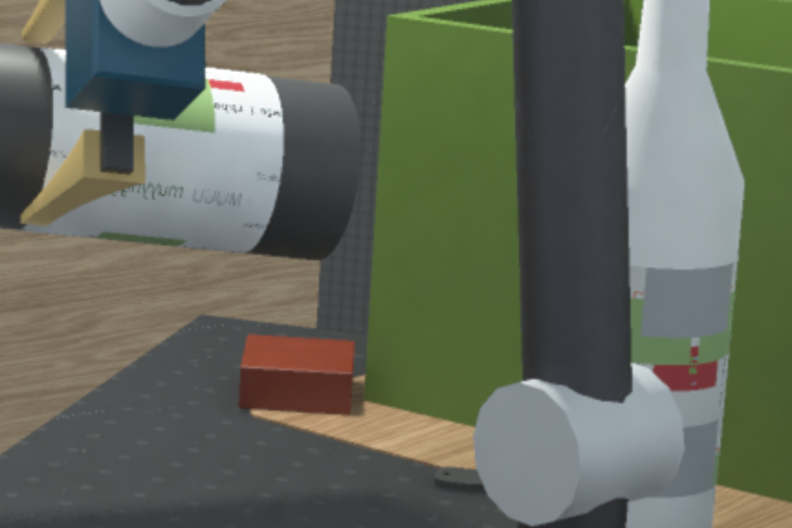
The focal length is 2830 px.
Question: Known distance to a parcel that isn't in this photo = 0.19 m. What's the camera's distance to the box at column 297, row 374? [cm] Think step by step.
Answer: Physical size ≈ 6.1 cm
Opposite edges: (240, 371), (350, 377)
Size in the image = √((350 − 240)² + (377 − 371)²) = 110 px
Depth = focal length × physical size / size in the image = 2830 × 6.1 / 110 = 156.9 cm
